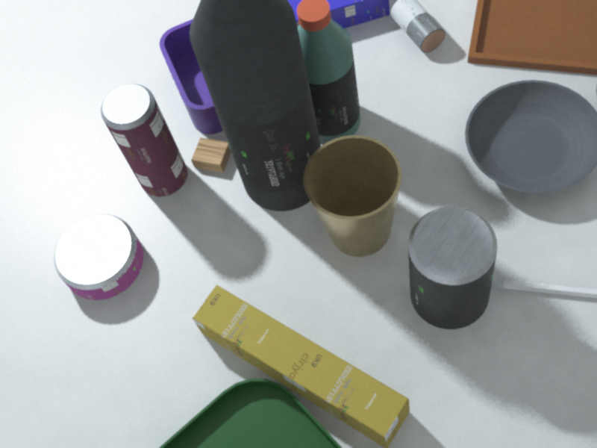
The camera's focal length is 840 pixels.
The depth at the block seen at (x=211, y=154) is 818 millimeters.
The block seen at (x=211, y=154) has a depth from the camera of 818 millimeters.
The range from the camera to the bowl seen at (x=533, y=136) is 793 millimeters.
